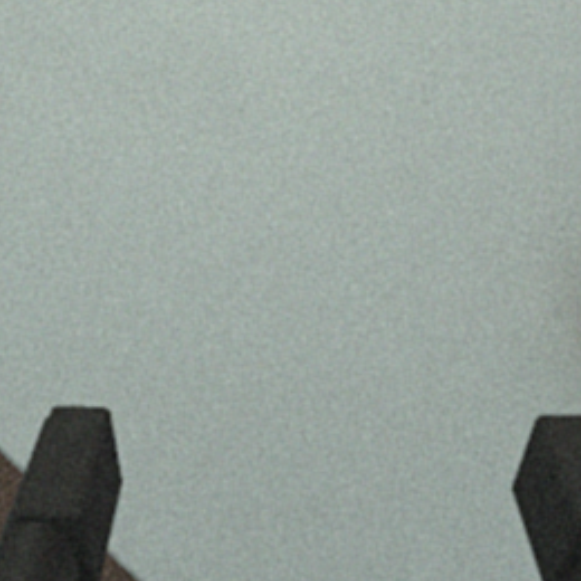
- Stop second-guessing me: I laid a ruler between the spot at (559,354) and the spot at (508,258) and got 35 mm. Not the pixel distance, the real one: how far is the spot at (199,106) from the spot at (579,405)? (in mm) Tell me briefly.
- Straight line: 153 mm.
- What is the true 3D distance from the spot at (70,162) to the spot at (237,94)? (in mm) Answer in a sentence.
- I get 56 mm.
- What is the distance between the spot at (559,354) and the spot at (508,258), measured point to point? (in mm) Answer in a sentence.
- It's 35 mm, as stated.
